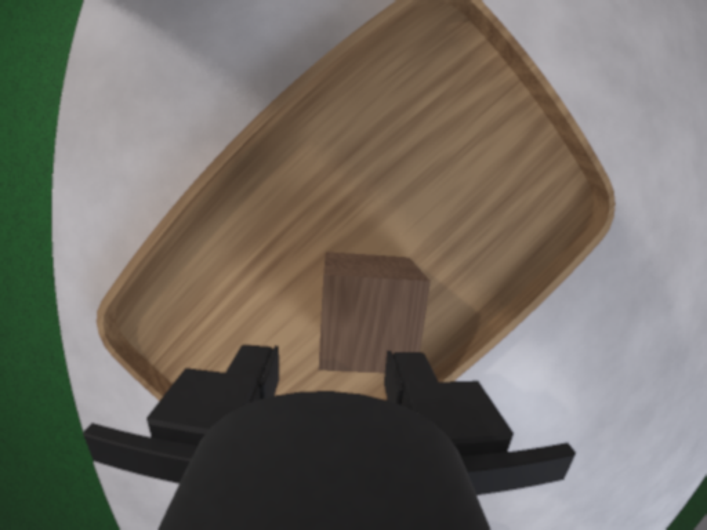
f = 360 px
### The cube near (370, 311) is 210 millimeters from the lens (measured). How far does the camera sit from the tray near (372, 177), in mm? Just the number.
252

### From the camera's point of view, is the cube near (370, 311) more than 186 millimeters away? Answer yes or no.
yes

